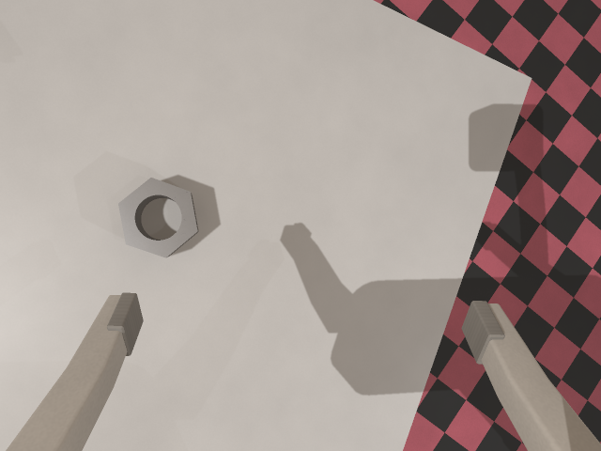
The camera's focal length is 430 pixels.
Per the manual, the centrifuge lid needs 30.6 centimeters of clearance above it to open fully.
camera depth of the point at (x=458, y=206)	28.5 centimeters
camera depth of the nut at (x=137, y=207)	22.4 centimeters
